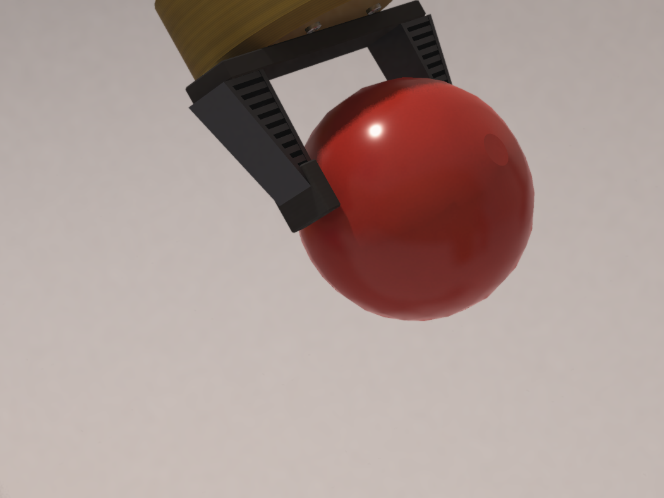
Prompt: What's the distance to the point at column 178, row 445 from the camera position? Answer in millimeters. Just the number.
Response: 1871

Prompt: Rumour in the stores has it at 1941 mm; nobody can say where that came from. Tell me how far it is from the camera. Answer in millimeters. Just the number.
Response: 1871

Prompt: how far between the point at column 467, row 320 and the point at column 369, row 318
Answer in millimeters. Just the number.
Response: 119

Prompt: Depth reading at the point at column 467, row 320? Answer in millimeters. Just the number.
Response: 2073

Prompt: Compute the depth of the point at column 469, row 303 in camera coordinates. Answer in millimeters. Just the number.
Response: 532

